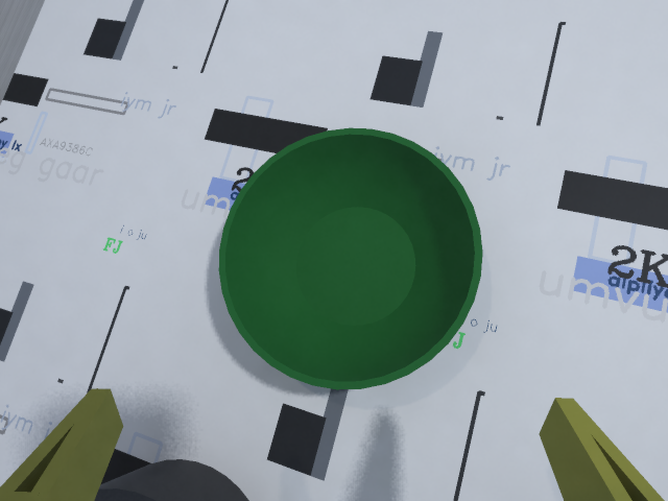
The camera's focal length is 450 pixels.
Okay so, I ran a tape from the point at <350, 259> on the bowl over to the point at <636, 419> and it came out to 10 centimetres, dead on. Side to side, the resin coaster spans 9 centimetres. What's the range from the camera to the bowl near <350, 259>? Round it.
The camera is 16 centimetres from the bowl near <350, 259>.
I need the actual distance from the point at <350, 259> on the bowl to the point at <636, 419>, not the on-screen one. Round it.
10 centimetres, as you mentioned.
